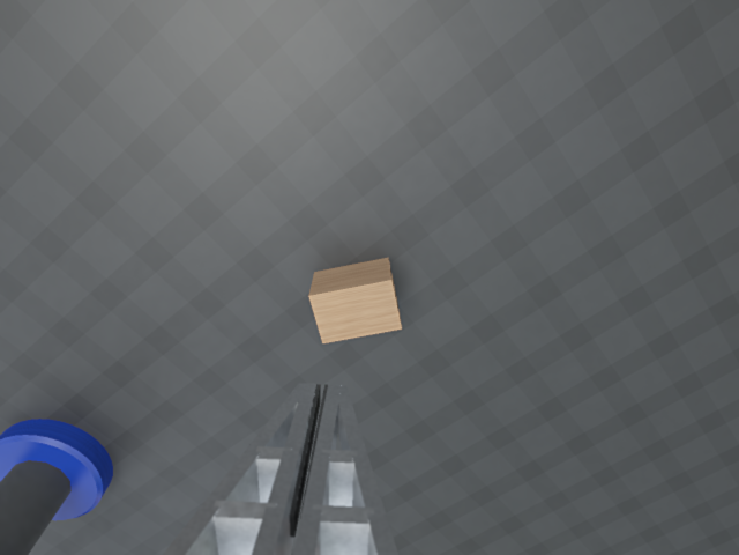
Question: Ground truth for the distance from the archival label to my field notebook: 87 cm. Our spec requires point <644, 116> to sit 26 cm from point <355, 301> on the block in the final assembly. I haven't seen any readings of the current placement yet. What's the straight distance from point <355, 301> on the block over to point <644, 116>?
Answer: 20.1 cm

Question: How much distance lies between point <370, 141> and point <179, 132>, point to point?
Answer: 11.1 cm

